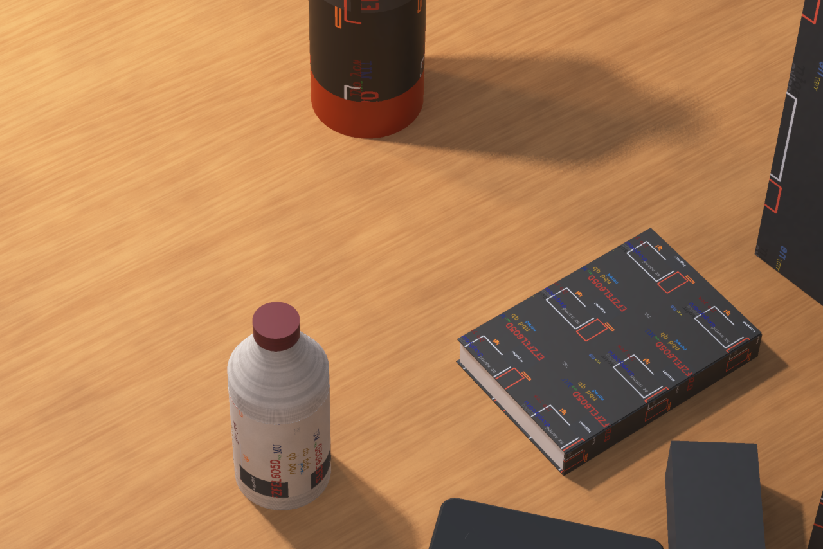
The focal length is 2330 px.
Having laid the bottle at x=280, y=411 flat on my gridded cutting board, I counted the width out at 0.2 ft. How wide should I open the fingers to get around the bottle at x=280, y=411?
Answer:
0.2 ft
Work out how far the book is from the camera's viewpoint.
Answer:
5.1 ft
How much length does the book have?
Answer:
0.6 ft
